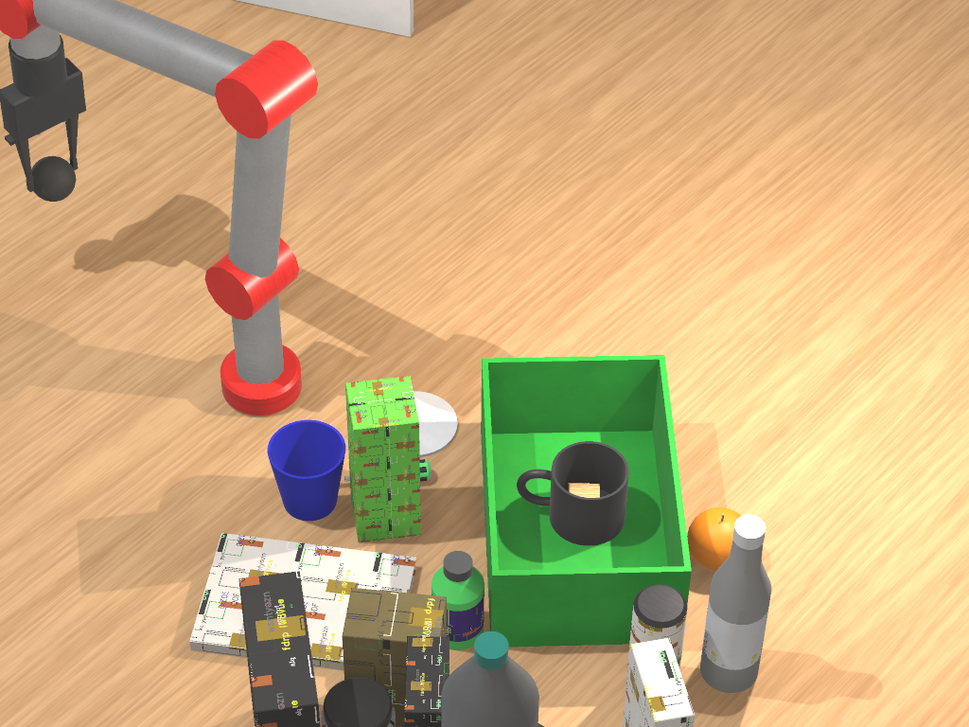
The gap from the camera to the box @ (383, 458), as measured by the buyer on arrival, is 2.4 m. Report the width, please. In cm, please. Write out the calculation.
Distance from the camera ≈ 240.0 cm, as given
Edges: (349, 460), (419, 457)
Apparent size = √((419 − 349)² + (460 − 457)²) = 70 px
Focal length ≈ 2310 px
Real size = distance from the camera × apparent size ÷ focal length = 240.0 × 70 ÷ 2310 = 7.3 cm
